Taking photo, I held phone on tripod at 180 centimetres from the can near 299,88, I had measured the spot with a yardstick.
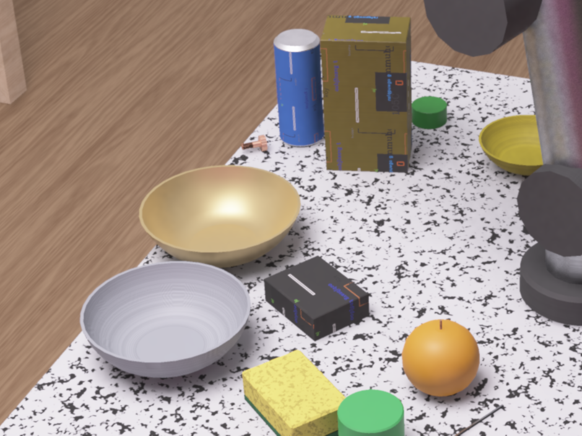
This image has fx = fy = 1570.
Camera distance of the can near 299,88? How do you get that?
Distance = 180.0 cm (given)
Answer: 180.0 cm
